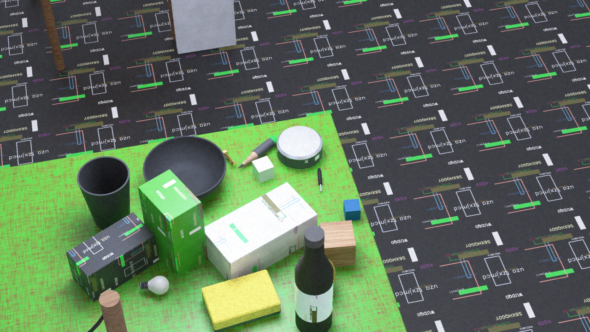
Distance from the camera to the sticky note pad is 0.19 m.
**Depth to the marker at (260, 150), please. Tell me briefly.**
Around 2.02 m.

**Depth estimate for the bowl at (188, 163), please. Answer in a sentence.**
Its depth is about 2.01 m.

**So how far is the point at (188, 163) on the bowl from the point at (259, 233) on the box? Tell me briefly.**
About 0.26 m apart.

